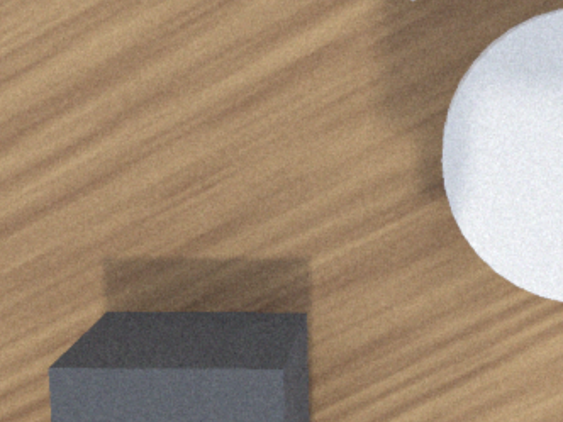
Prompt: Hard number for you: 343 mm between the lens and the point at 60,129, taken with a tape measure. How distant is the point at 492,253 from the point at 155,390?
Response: 86 mm

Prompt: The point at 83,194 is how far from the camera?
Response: 345 mm

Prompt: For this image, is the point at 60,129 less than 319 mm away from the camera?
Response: No

